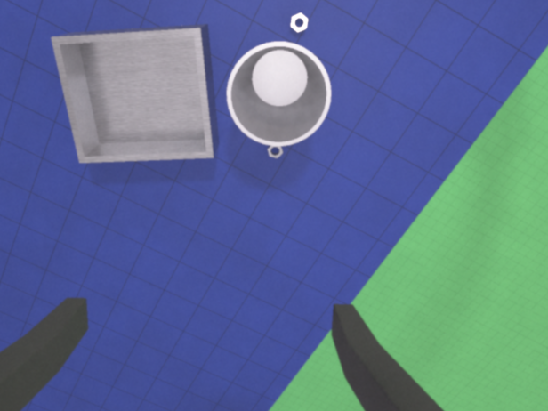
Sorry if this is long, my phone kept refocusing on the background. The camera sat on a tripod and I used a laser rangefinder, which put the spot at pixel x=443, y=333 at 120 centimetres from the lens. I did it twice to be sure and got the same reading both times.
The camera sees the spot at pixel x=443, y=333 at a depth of 120 centimetres.
